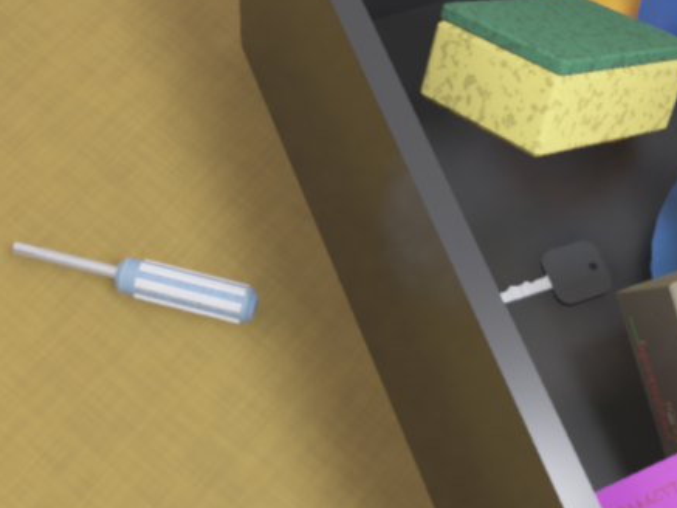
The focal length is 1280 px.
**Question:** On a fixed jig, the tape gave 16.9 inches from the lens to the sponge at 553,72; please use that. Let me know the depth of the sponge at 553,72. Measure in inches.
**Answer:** The depth is 16.9 inches.

